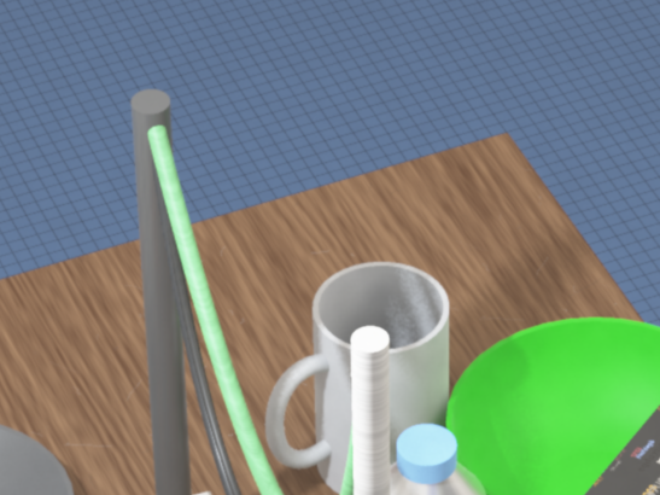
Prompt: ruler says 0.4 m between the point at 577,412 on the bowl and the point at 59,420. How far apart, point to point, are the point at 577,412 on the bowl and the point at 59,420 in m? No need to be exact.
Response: 0.4 m.

